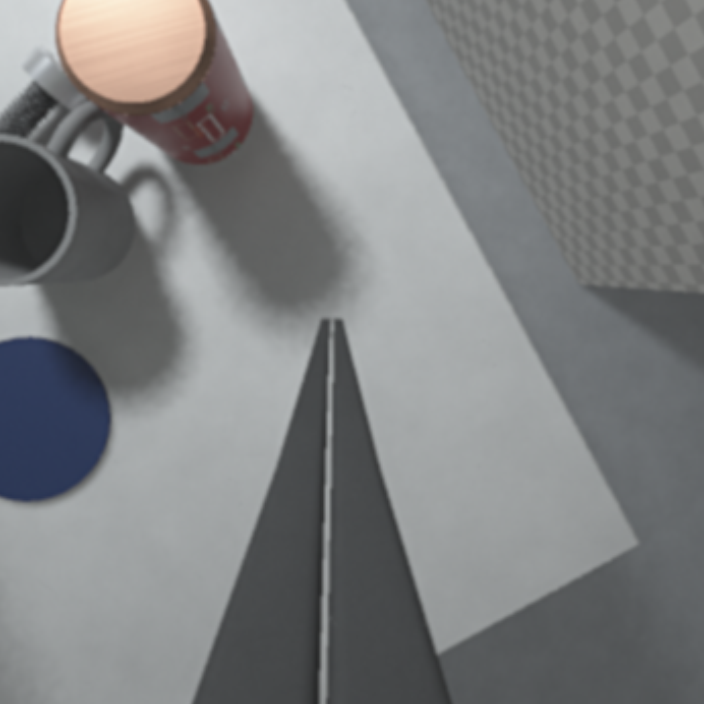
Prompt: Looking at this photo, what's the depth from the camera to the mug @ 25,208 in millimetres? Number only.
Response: 328

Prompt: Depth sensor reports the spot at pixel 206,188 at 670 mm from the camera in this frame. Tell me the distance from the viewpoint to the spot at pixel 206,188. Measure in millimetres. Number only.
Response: 670

